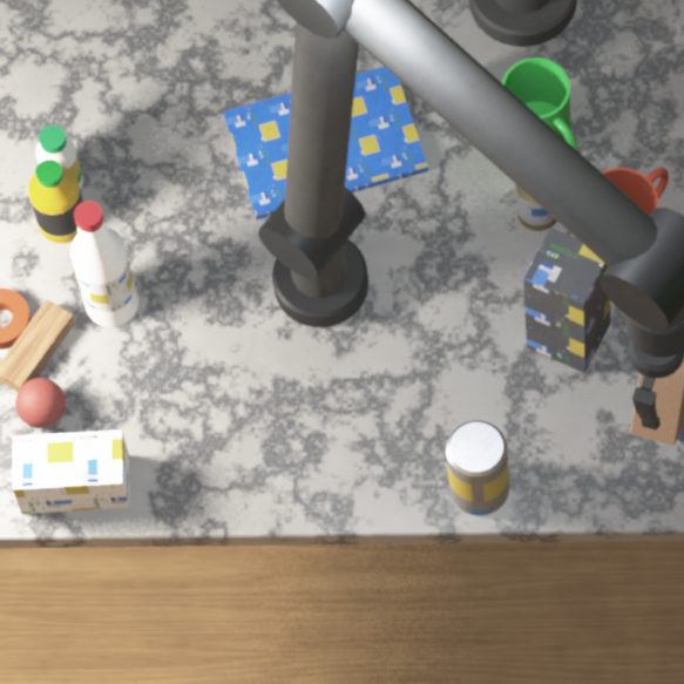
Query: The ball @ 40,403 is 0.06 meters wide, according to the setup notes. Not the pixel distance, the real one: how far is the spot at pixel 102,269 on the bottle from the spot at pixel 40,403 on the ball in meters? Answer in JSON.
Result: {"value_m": 0.18}
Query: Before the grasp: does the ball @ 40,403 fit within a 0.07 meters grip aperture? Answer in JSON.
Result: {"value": true}
